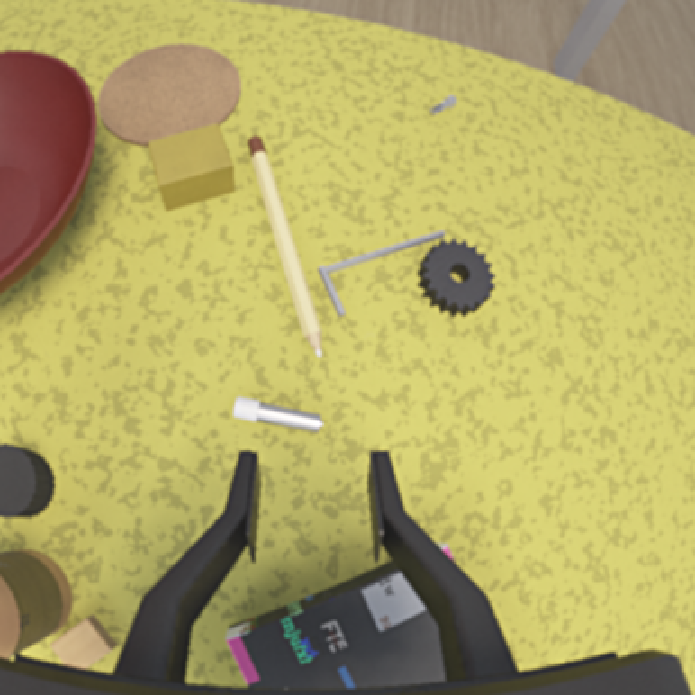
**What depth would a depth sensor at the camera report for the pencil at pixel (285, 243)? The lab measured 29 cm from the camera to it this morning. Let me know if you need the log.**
29 cm.

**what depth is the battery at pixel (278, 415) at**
Around 26 cm.

